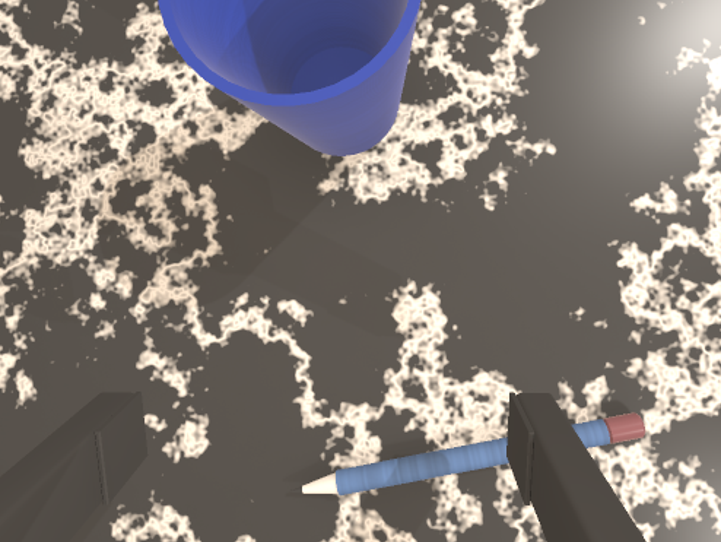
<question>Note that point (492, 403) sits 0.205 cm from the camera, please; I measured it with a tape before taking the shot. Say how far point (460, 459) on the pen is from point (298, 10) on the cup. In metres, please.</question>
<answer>approximately 0.177 m</answer>
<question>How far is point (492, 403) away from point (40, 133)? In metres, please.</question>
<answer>approximately 0.224 m</answer>
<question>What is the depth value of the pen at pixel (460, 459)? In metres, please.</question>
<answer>approximately 0.196 m</answer>
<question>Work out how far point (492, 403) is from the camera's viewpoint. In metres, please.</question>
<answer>0.205 cm can't be right. It looks like about 0.205 m.</answer>
